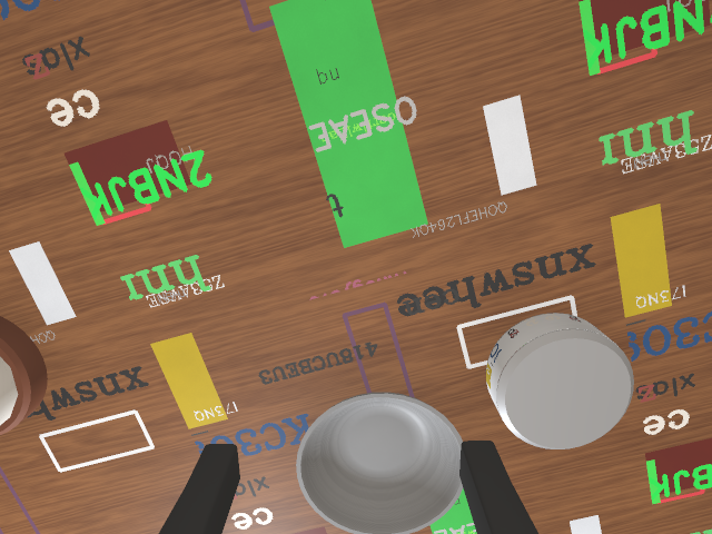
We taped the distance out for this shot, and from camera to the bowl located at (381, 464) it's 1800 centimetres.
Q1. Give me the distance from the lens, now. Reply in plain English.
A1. About 33.8 centimetres, going by the photo. Is 1800 centimetres a typo?

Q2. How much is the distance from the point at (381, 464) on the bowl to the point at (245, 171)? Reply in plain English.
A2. Around 22.8 centimetres, point to point.

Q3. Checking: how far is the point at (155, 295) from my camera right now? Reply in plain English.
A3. Estimated at 30.8 centimetres.

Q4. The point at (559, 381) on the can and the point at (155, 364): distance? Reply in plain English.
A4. About 26.8 centimetres apart.

